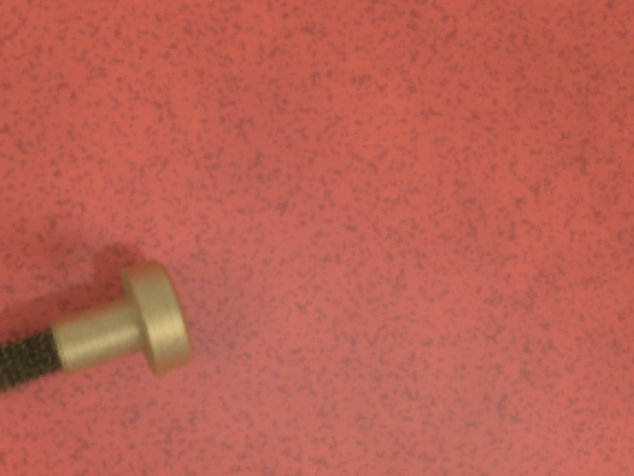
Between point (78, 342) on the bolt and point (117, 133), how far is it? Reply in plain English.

Approximately 79 millimeters.

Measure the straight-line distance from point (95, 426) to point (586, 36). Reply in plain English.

Estimated: 256 millimeters.

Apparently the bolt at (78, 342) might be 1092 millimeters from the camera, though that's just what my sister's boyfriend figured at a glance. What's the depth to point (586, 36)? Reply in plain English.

I'd estimate 360 millimeters.

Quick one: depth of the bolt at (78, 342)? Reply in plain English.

Roughly 259 millimeters.

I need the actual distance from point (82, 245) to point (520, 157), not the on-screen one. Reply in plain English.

Around 183 millimeters, point to point.

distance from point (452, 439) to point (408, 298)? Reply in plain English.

About 58 millimeters.

